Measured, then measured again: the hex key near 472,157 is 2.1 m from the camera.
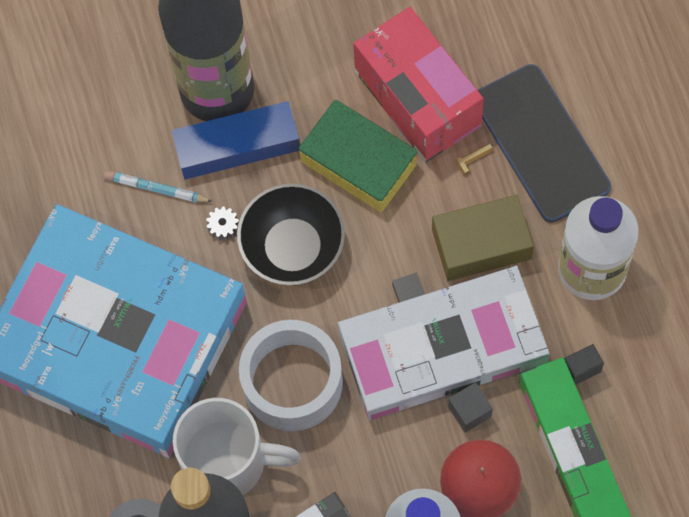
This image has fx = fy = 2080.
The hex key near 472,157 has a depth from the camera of 2.1 m.
